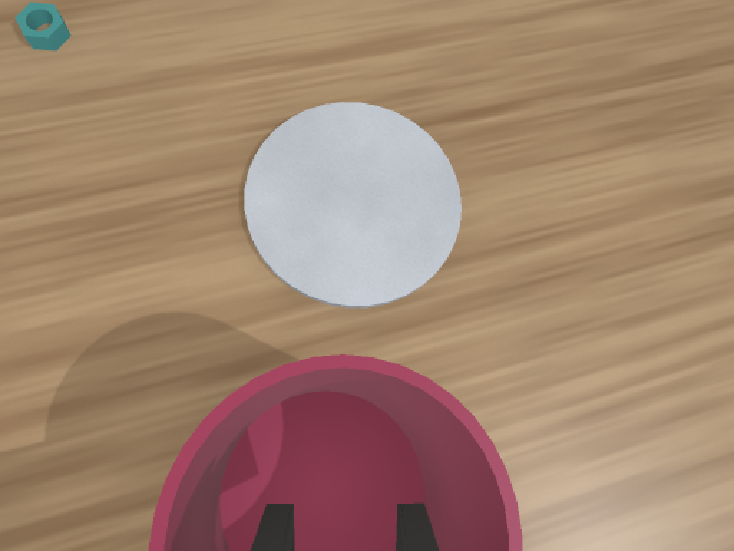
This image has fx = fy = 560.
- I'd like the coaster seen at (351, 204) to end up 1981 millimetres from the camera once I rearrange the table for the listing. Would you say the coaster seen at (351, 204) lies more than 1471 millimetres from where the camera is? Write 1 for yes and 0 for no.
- 0
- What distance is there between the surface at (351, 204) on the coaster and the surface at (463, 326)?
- Around 66 millimetres.
